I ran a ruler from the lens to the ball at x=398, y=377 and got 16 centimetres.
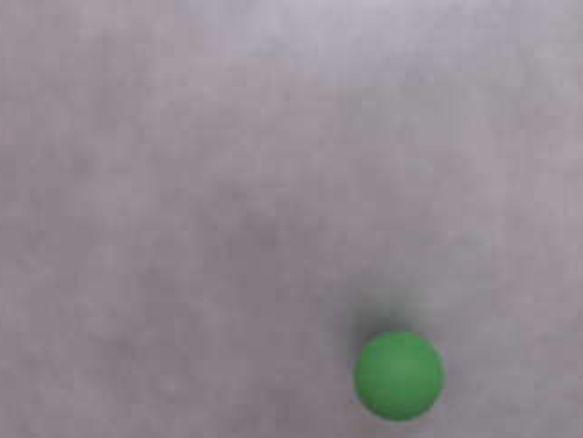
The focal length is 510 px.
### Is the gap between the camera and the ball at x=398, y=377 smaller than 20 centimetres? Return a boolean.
true

